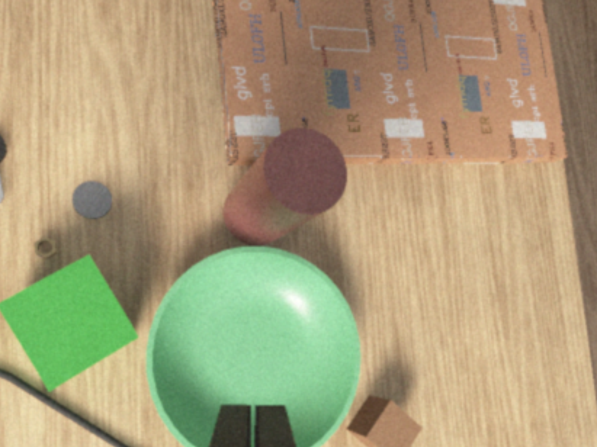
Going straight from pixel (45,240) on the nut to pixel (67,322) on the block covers 0.058 m.
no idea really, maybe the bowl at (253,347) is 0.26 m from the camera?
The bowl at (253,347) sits 0.267 m from the camera.
